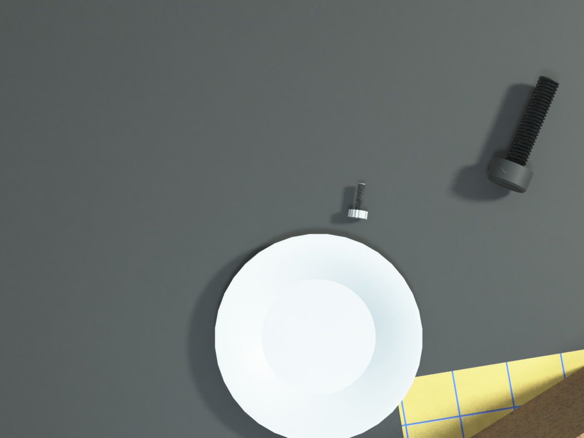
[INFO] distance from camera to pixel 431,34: 84.2 centimeters.
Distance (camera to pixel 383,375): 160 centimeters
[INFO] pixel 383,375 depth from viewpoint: 160 centimeters.
